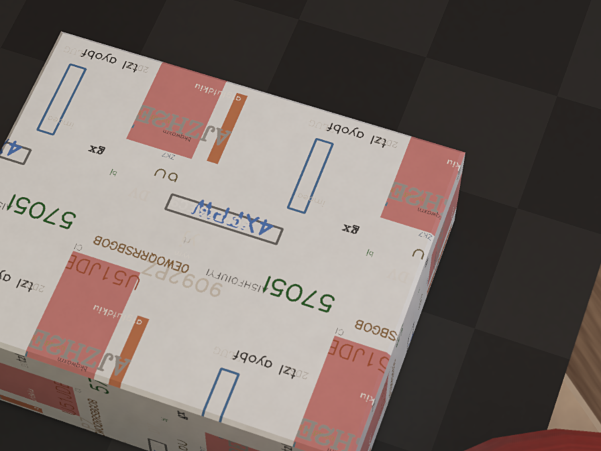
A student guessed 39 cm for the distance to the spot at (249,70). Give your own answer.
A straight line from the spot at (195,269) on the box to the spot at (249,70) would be 7 cm long.
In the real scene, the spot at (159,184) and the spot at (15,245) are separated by 2.9 cm, point to point.
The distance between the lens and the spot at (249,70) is 39.1 cm.
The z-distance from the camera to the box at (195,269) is 33.6 cm.
